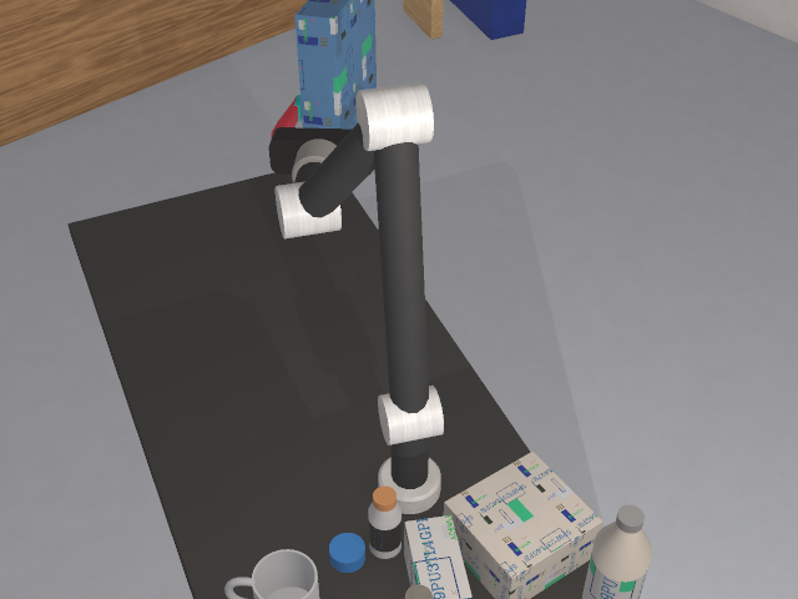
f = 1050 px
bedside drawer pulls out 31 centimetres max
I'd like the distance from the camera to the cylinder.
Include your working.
Real span ≈ 4.5 cm
Edge pixels: (329, 552), (364, 552)
Span in pixels = 364 - 329 = 35 px
Distance = focal length * real span / span in pixels = 1050 * 4.5 / 35 = 135.0 cm
